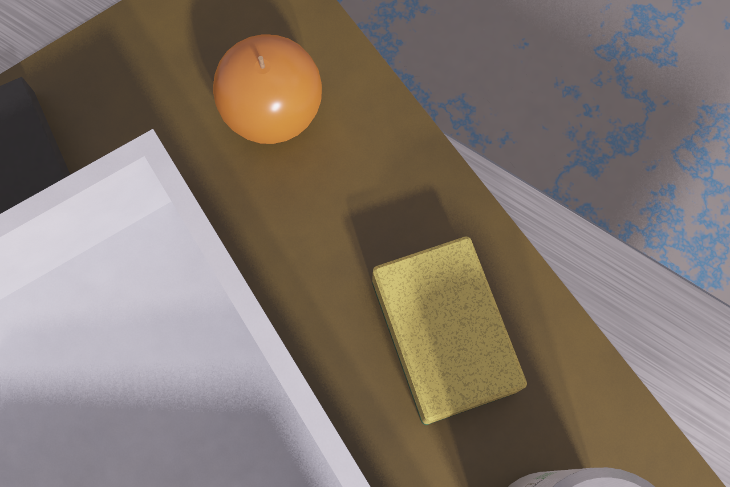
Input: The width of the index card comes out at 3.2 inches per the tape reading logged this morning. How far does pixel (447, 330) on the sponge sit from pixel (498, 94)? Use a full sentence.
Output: The Euclidean distance from pixel (447, 330) on the sponge to pixel (498, 94) measures 33.5 inches.
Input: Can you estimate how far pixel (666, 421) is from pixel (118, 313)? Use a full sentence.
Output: A straight line from pixel (118, 313) to pixel (666, 421) would be 12.3 inches long.
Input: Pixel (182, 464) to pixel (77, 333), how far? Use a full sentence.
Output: A string stretched from pixel (182, 464) to pixel (77, 333) would measure 3.7 inches.
